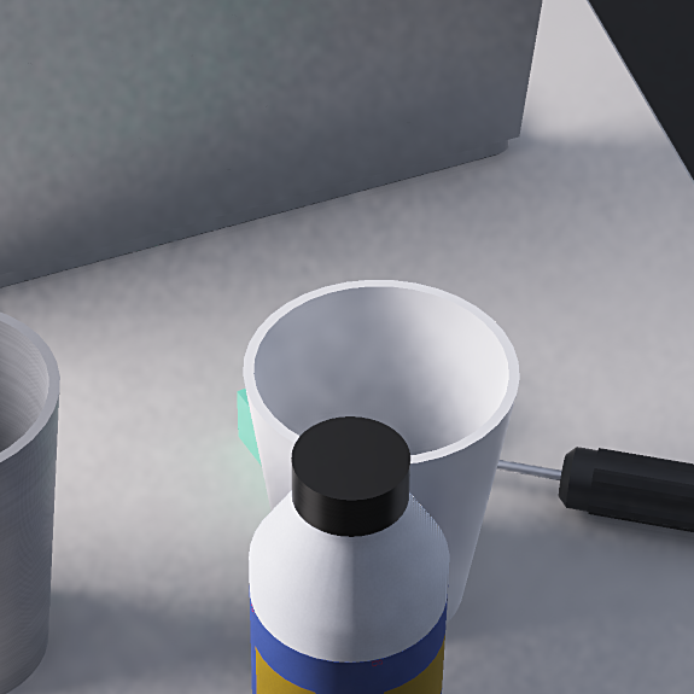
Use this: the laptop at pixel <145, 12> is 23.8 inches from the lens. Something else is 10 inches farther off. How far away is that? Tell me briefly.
It works out to 33.8 inches.
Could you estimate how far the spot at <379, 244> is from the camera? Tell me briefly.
The depth of the spot at <379, 244> is 26.8 inches.
